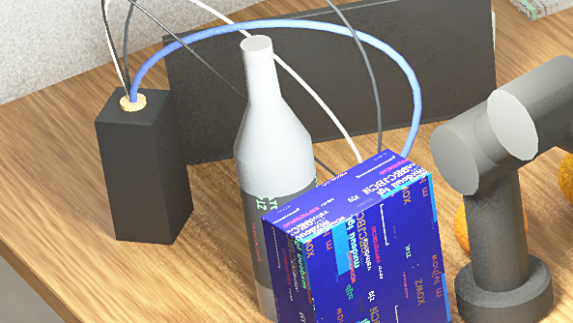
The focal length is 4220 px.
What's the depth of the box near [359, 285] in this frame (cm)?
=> 394 centimeters
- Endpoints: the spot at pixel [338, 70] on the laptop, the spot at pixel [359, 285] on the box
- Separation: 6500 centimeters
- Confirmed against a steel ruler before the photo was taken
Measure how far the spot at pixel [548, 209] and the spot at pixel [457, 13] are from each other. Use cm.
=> 22 centimeters
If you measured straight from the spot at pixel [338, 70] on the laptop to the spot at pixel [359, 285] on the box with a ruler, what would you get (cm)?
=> That 6500 centimeters doesn't fit this picture. I'd estimate 43 centimeters.
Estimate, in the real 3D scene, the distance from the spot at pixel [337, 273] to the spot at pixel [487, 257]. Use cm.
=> 20 centimeters
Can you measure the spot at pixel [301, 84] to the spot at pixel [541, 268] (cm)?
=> 37 centimeters
